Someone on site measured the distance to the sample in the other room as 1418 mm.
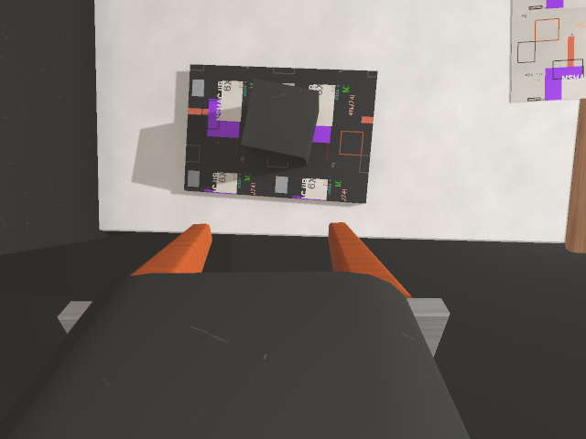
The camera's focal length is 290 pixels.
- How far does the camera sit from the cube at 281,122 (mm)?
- 268 mm
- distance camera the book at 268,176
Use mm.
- 333 mm
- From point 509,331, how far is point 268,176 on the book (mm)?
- 1095 mm
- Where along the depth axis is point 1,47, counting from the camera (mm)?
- 248 mm
